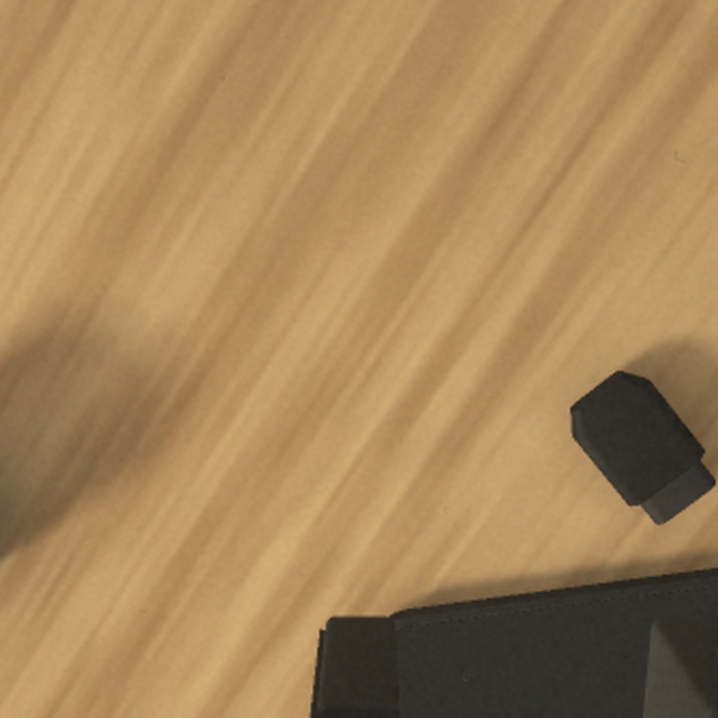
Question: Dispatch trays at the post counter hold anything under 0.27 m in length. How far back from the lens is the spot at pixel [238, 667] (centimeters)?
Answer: The distance between the lens and the spot at pixel [238, 667] is 25.5 cm.

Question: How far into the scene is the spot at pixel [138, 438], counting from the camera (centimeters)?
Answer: The spot at pixel [138, 438] is at a depth of 24.5 cm.

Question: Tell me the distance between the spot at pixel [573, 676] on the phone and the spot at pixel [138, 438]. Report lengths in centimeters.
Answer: Taking depth into account, the spot at pixel [573, 676] on the phone and the spot at pixel [138, 438] are 13.1 cm apart.

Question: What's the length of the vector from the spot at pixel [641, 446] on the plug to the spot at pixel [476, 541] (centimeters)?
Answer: The direct distance between the spot at pixel [641, 446] on the plug and the spot at pixel [476, 541] works out to 5 cm.

